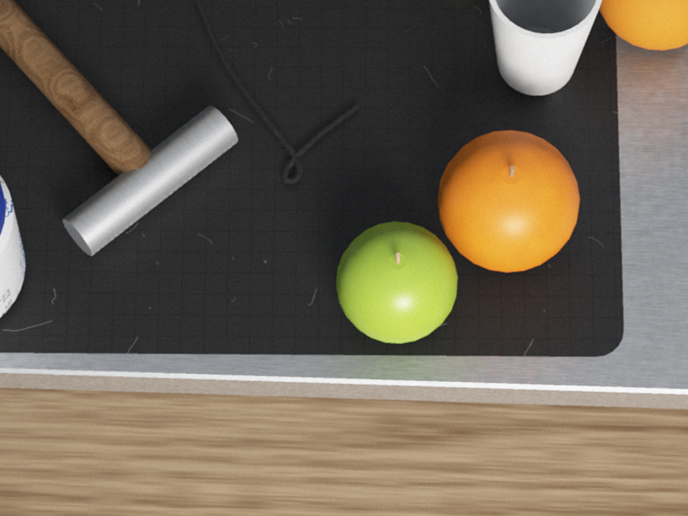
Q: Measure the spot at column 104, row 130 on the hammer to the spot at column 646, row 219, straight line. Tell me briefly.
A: Looks like 1ft.
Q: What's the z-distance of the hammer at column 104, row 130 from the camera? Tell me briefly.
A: Roughly 6.2ft from the viewpoint.
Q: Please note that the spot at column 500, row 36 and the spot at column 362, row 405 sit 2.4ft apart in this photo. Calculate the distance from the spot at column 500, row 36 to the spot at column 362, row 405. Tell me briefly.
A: I get 2.4ft.
